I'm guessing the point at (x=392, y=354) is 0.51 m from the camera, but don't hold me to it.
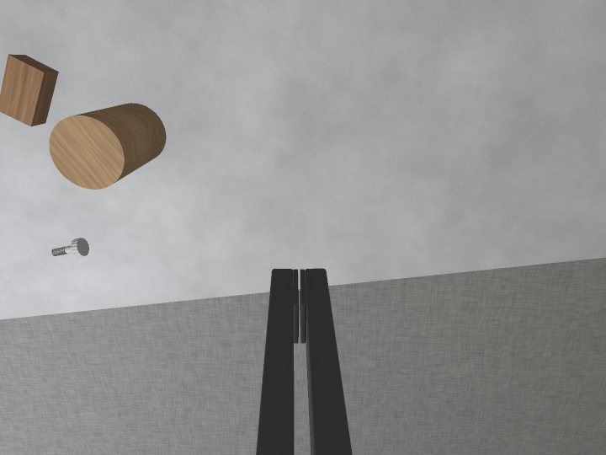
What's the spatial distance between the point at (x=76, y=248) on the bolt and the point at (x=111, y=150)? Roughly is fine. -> Approximately 0.12 m
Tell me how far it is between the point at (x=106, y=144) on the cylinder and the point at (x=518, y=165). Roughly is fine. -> Approximately 0.26 m
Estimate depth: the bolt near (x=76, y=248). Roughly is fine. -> Approximately 0.29 m
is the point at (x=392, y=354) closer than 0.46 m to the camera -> Yes
